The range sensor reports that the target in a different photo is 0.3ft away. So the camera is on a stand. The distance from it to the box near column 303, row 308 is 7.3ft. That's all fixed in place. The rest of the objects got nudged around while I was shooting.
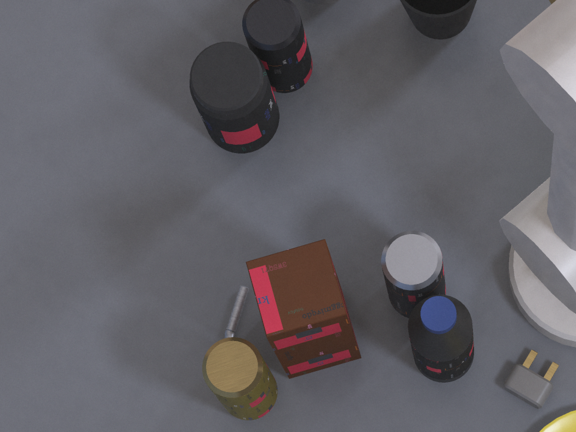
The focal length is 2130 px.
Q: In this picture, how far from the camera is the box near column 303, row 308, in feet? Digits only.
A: 7.3
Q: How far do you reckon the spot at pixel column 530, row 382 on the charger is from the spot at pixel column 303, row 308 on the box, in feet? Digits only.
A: 1.1
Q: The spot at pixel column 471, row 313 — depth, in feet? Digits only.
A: 8.1
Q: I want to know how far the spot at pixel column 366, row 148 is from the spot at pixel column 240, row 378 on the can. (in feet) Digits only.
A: 1.2
